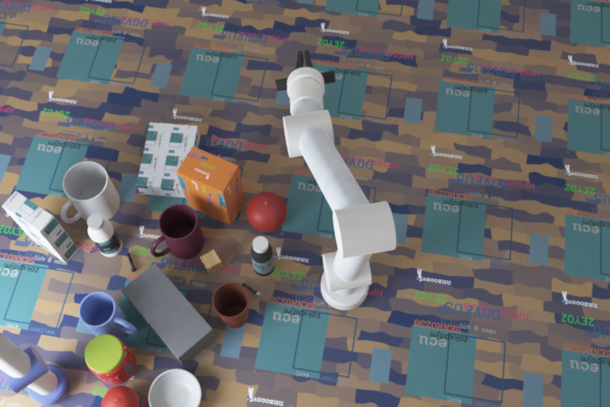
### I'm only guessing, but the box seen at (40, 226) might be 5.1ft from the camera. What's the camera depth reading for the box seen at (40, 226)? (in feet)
4.6ft, roughly.

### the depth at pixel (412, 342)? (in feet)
The depth is 4.8ft.

